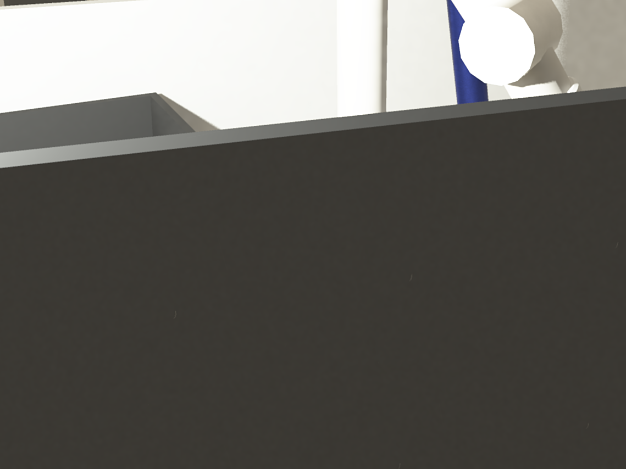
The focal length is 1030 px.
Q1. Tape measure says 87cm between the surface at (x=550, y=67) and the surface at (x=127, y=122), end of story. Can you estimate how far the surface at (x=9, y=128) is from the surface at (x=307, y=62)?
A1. Straight line: 53cm.

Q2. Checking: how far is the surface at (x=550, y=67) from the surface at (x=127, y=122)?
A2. Straight line: 87cm.

